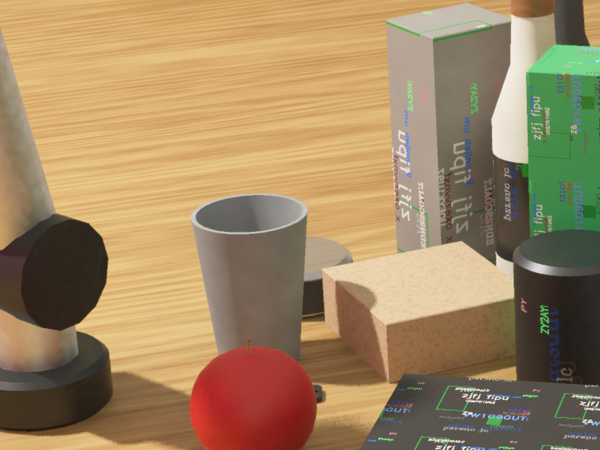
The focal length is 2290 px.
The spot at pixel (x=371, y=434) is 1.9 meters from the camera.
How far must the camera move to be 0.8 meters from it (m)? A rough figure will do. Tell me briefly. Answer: It works out to 1.1 meters.
